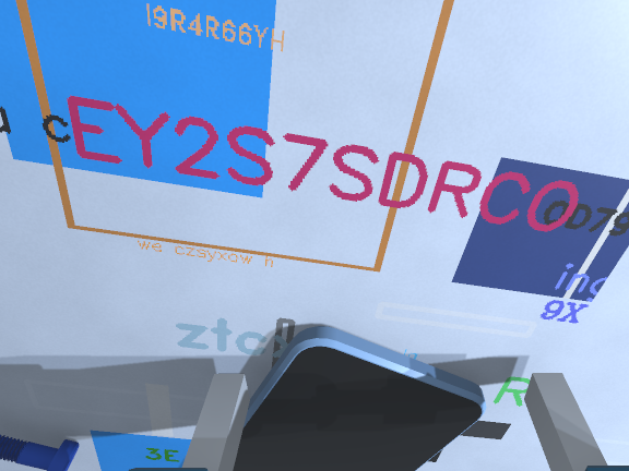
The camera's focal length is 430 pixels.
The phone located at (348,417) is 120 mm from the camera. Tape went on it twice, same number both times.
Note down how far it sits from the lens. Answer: 120 mm
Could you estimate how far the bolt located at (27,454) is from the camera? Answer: 138 mm
